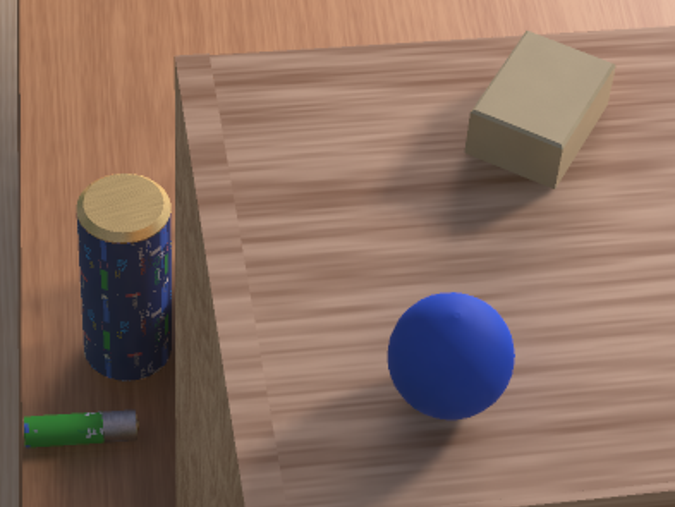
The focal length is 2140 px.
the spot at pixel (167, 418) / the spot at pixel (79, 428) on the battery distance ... 0.057 m.
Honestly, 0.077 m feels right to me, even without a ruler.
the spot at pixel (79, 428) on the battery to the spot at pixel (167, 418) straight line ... 0.057 m.
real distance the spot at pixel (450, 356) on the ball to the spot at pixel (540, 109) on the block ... 0.158 m.
